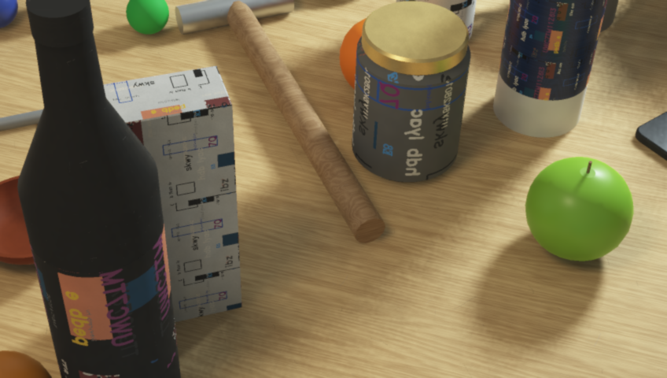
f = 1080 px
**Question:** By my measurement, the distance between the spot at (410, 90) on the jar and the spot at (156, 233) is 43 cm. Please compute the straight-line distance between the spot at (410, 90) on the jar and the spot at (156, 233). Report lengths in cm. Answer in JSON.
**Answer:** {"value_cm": 43}

